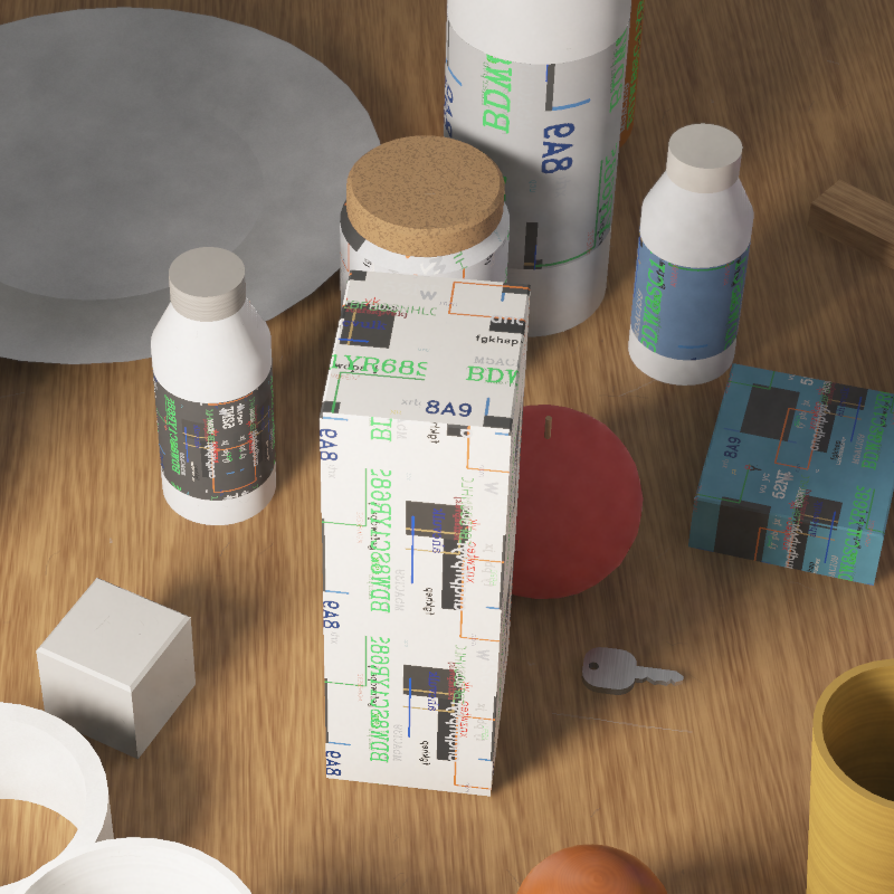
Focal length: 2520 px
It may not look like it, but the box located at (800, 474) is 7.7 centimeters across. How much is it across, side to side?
7.7 centimeters
